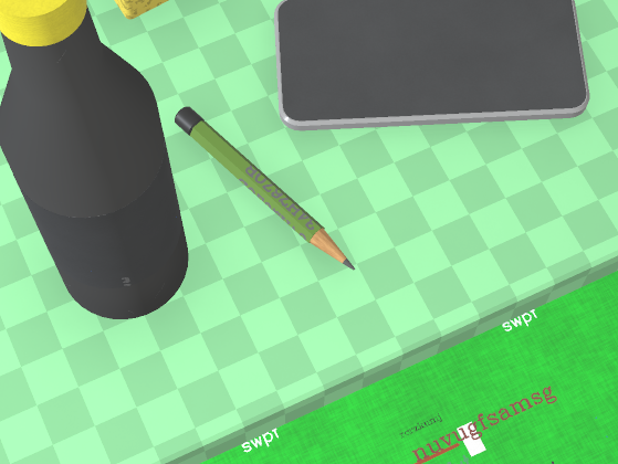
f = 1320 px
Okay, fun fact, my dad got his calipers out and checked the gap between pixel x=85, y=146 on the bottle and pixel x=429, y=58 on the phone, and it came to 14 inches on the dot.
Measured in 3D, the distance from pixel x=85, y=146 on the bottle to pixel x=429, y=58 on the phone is 14 inches.
